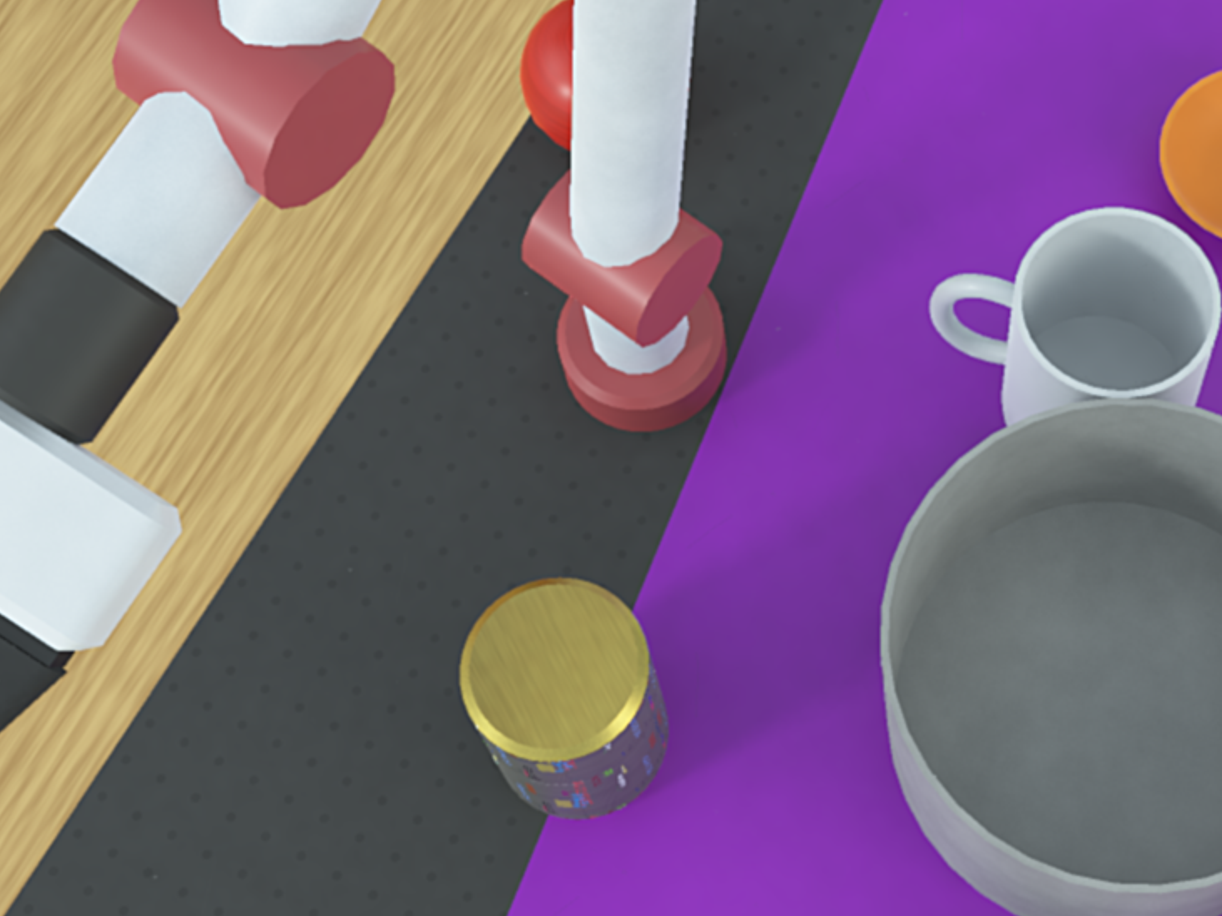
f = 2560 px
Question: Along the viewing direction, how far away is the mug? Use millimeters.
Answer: approx. 1181 millimetres

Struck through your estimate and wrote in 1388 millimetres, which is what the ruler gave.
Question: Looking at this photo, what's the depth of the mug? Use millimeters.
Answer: 1388 millimetres

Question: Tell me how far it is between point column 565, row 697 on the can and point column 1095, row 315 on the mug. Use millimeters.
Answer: approx. 378 millimetres

